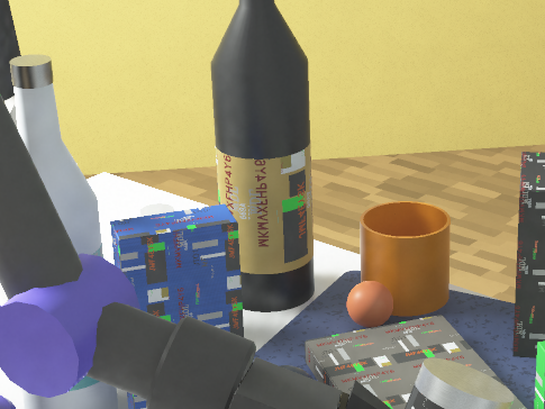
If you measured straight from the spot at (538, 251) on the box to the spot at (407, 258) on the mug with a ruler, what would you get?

My estimate is 0.141 meters.

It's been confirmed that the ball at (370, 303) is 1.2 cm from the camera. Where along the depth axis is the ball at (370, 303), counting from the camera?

It looks closer to 1.169 meters, so I'd double-check that 1.2 cm.

